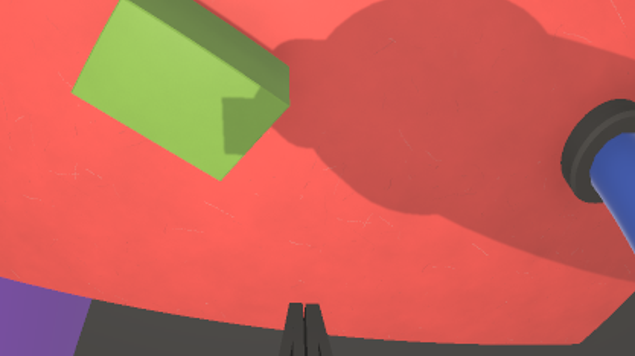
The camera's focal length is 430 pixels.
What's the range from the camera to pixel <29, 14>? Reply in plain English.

The z-distance from the camera to pixel <29, 14> is 21.2 cm.

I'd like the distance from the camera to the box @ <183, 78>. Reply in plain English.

Seen from the camera, the box @ <183, 78> lies at a depth of 19.8 cm.

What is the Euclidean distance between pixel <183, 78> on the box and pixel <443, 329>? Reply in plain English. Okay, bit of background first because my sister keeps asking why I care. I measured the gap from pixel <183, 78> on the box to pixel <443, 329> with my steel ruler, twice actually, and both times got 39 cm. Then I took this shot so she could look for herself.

Taking depth into account, pixel <183, 78> on the box and pixel <443, 329> are 39 cm apart.

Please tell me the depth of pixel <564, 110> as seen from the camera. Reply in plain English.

The distance from the camera to pixel <564, 110> is 27.8 cm.

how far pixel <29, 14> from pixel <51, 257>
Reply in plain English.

Measured in 3D, the distance from pixel <29, 14> to pixel <51, 257> is 23.9 cm.

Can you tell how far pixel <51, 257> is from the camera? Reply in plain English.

Pixel <51, 257> sits 35 cm from the camera.

